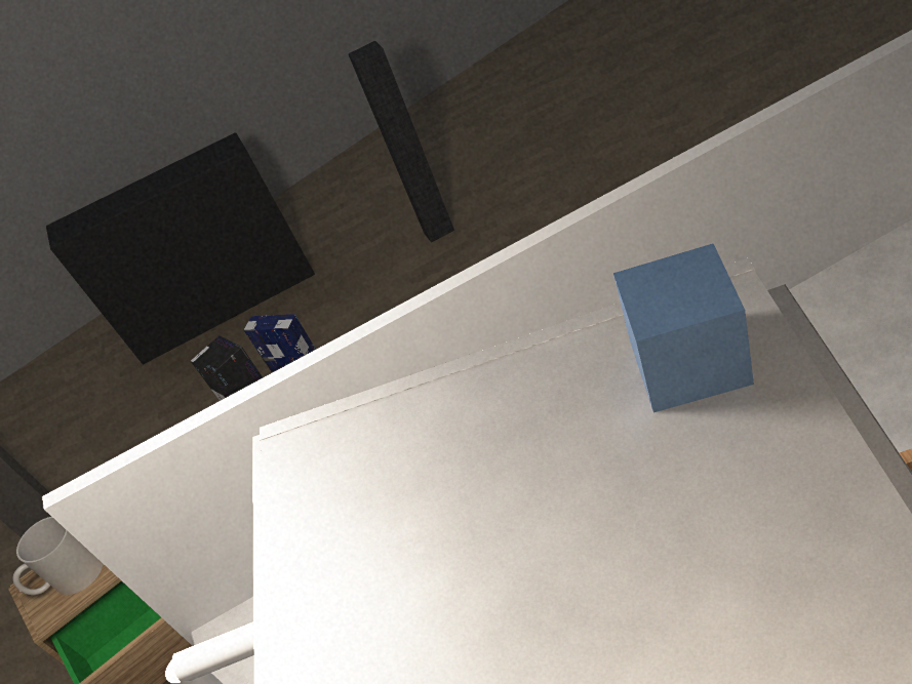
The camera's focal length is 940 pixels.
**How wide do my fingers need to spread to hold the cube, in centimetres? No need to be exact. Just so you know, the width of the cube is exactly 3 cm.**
3 cm.

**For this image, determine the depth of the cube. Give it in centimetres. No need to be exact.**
24 cm.

